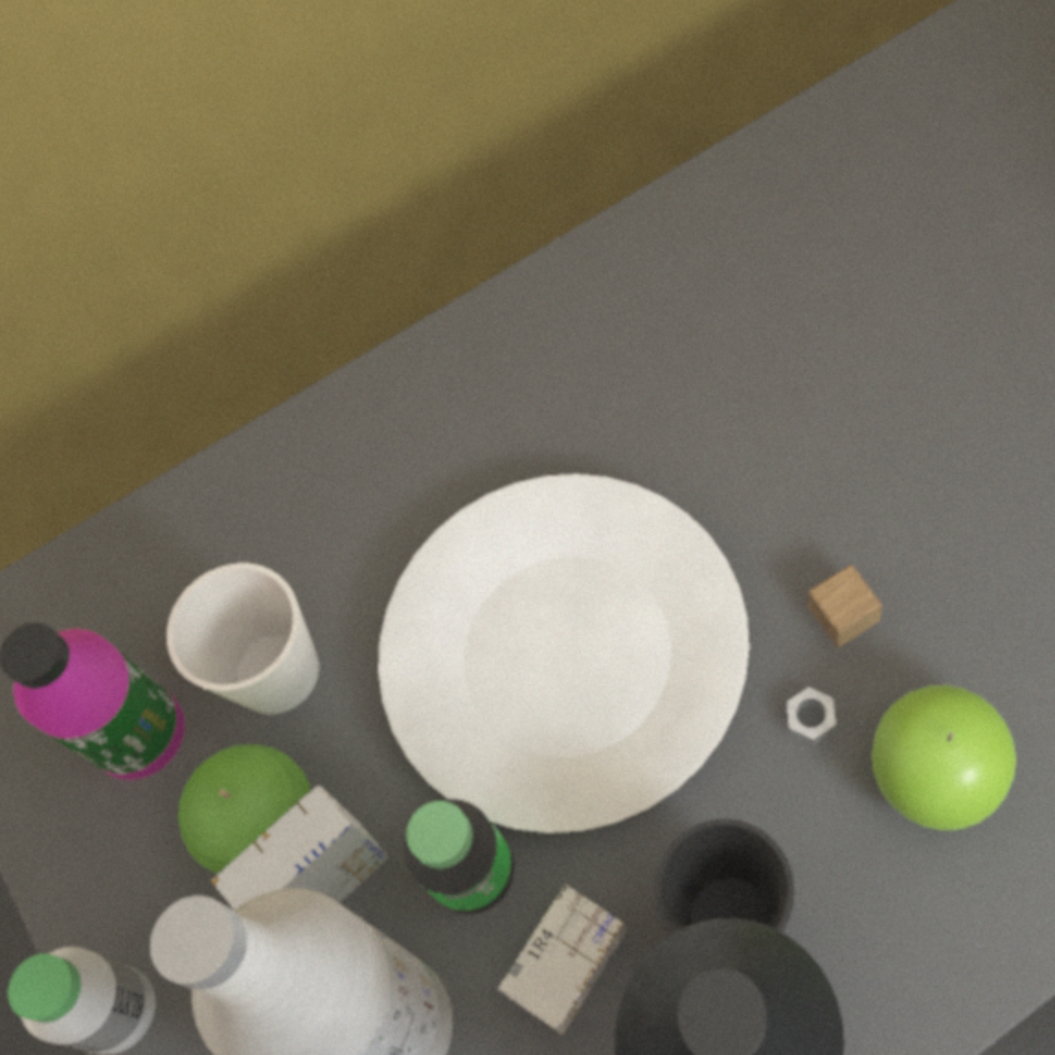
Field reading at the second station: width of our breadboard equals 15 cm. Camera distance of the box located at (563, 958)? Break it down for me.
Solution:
Actual size ≈ 4.0 cm
Opposite edges: (530, 938), (595, 979)
Apparent size = √((595 − 530)² + (979 − 938)²) = 77 px
Focal length ≈ 1600 px
Depth = focal length × actual size / apparent size = 1600 × 4.0 / 77 = 83.1 cm
